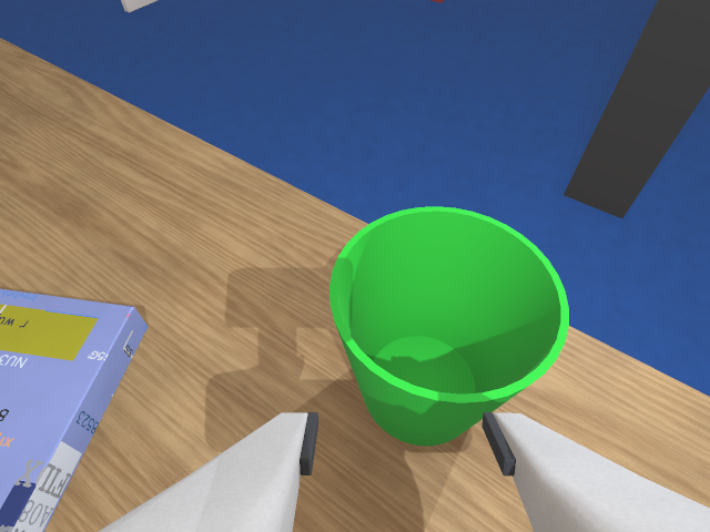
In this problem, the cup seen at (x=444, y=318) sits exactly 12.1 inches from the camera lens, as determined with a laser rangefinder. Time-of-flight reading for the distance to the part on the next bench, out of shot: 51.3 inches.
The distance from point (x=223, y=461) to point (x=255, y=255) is 11.2 inches.
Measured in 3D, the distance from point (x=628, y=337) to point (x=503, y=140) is 45 inches.
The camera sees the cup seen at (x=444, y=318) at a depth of 12.1 inches.
